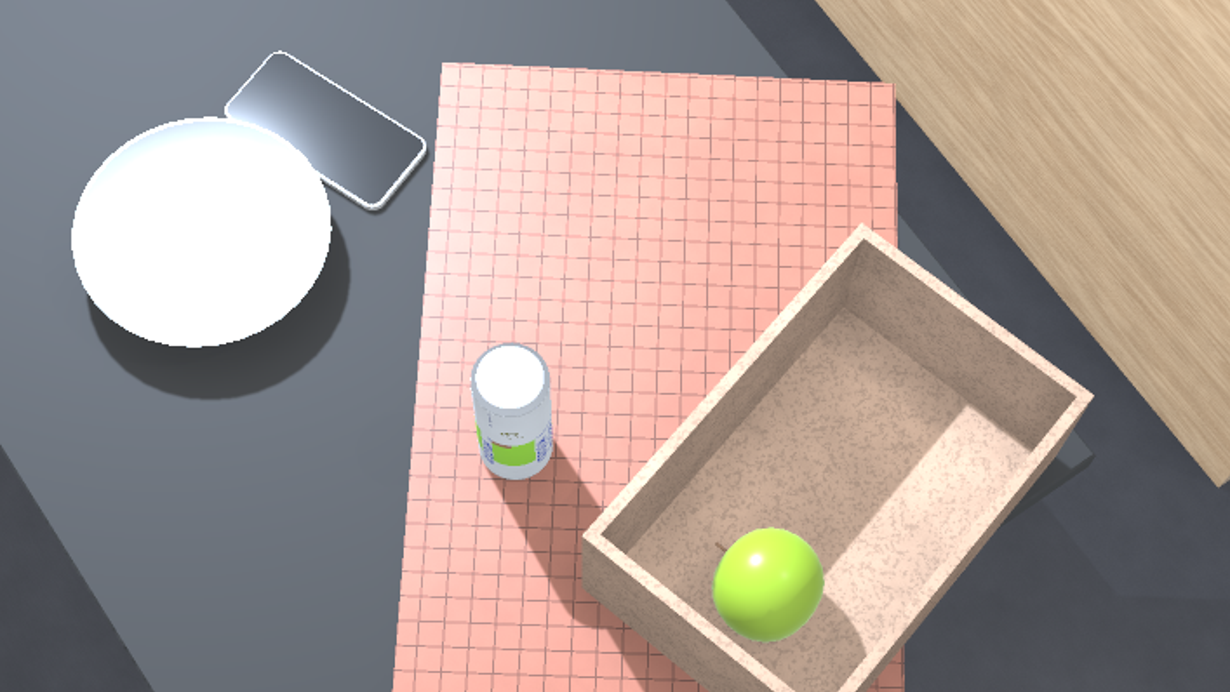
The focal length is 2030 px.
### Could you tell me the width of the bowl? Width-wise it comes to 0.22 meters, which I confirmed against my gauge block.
0.22 meters

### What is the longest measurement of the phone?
Roughly 0.18 meters

